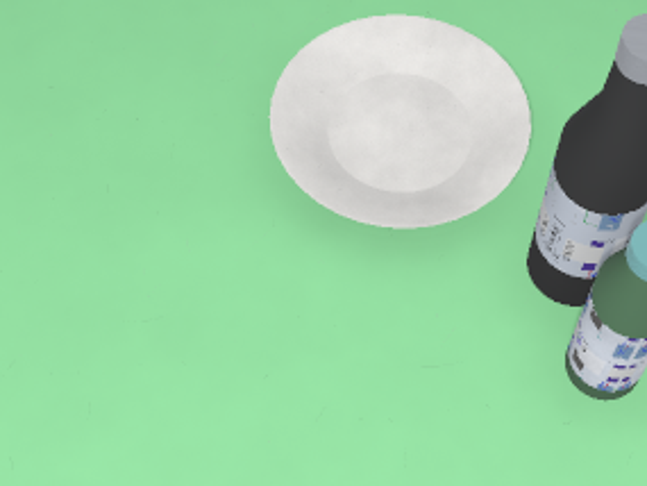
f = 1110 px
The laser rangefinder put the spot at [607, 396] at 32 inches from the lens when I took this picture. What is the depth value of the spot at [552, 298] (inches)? 34 inches
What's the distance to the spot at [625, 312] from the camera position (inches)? 28 inches
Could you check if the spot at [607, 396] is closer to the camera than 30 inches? no
